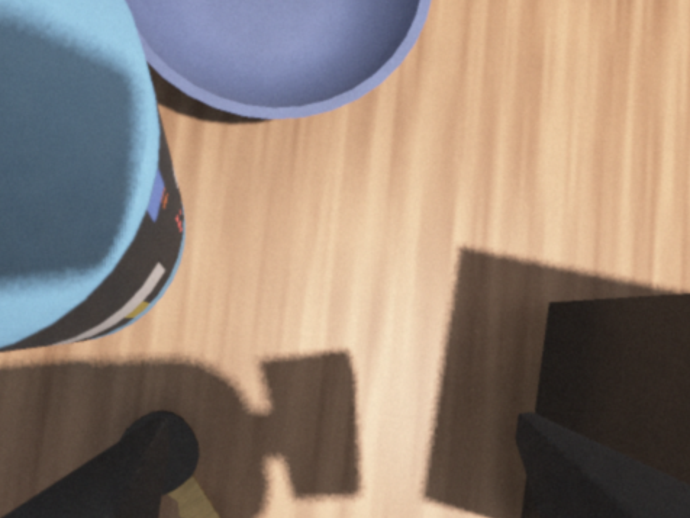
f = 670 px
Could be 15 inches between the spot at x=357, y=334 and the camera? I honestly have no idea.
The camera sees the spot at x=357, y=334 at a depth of 7.7 inches.
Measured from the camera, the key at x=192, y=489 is 7.1 inches away.
